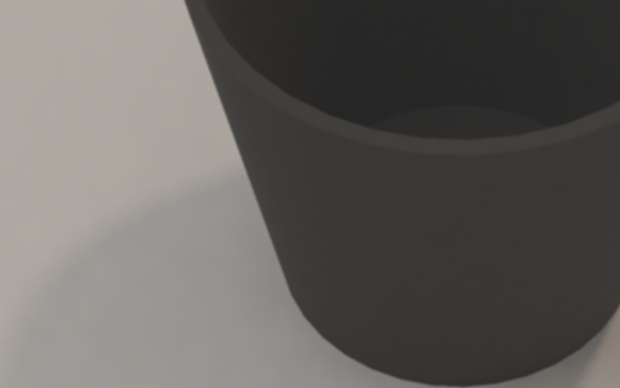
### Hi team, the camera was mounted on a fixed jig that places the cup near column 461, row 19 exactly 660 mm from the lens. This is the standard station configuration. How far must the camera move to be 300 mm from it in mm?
360

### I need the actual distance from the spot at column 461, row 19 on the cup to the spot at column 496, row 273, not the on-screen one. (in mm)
88

